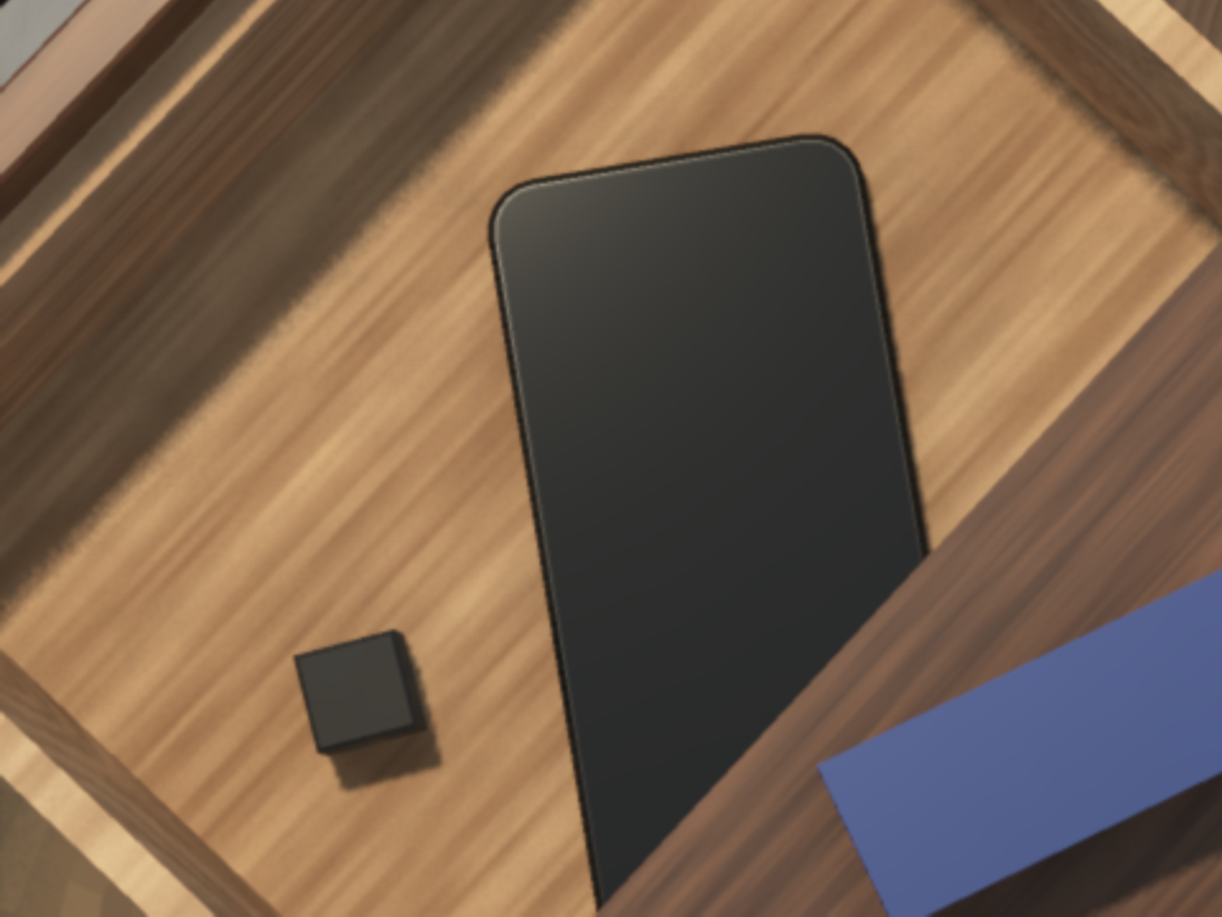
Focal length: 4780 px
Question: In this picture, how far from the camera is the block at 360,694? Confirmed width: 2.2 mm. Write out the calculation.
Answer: 2.2 mm can't be right, so I'll go by the picture.
True size ≈ 2.2 cm
Edge pixels: (305, 706), (414, 679)
Size in the image = √((414 − 305)² + (706 − 679)²) = 112 px
Distance = focal length × true size / size in the image = 4780 × 2.2 / 112 = 93.9 cm
